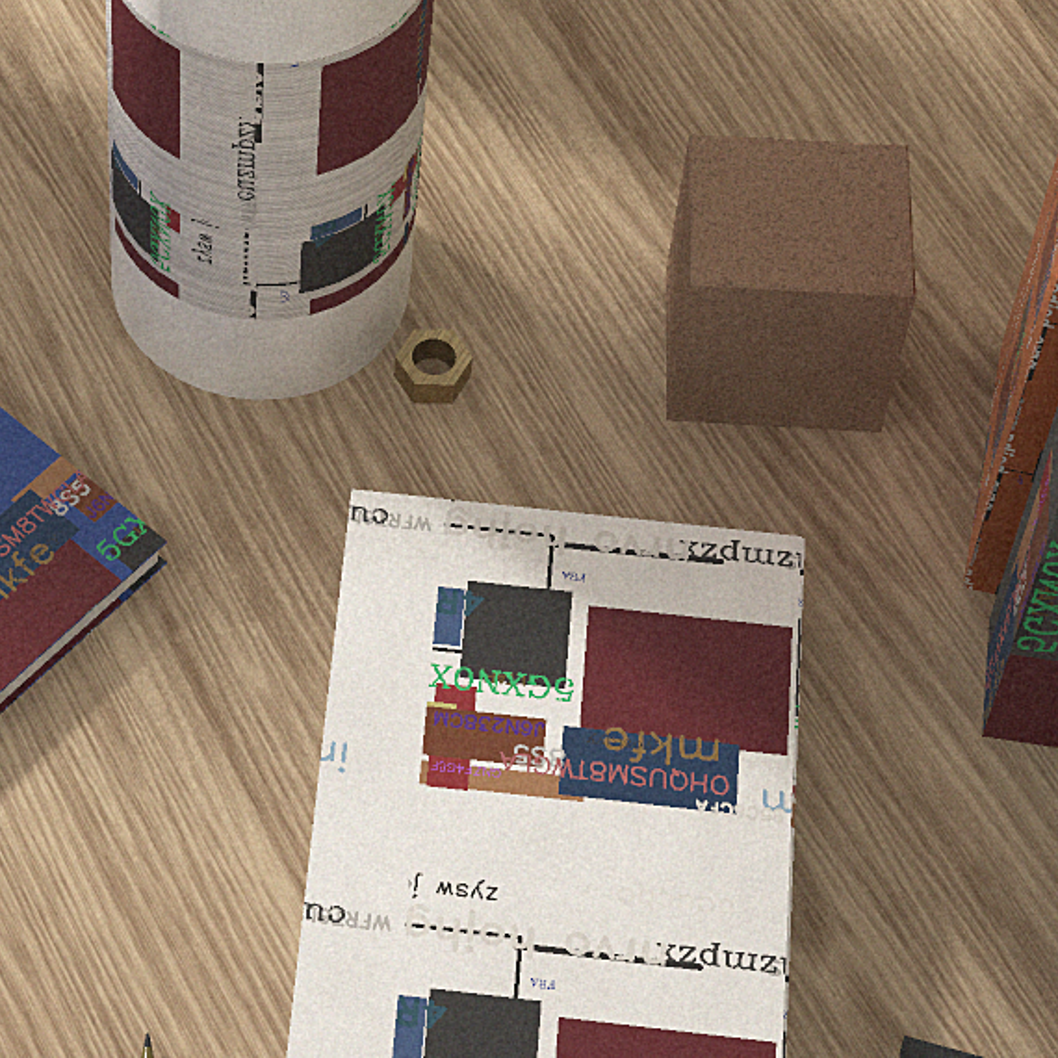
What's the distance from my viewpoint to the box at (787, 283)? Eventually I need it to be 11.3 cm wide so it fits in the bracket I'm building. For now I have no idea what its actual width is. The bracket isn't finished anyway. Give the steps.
Actual span ≈ 7.0 cm
Edges: (666, 277), (914, 290)
Span in the image = √((914 - 666)² + (290 - 277)²) = 248 px
Focal length ≈ 4040 px
Depth = focal length · actual span / span in the image = 4040 · 7.0 / 248 = 114.0 cm
